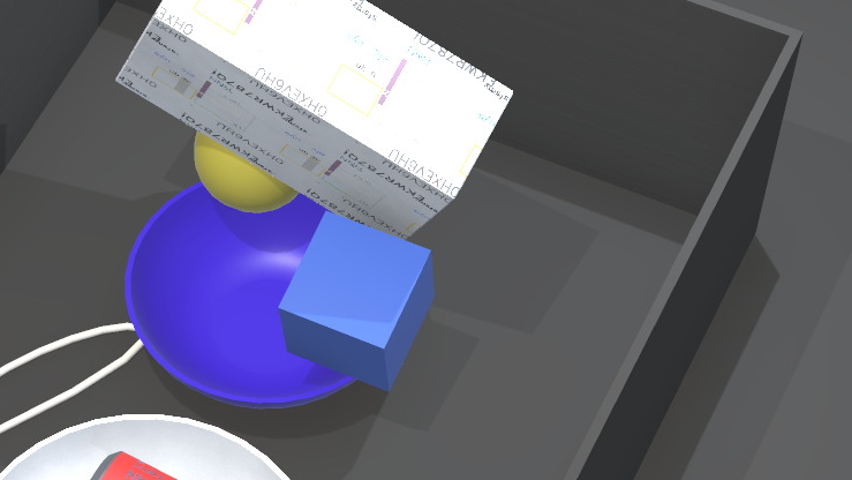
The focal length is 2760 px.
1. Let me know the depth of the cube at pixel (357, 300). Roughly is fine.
The camera is 138 cm from the cube at pixel (357, 300).
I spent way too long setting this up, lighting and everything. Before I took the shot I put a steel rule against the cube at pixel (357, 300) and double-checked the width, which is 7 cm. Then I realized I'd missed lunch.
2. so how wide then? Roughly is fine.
7 cm
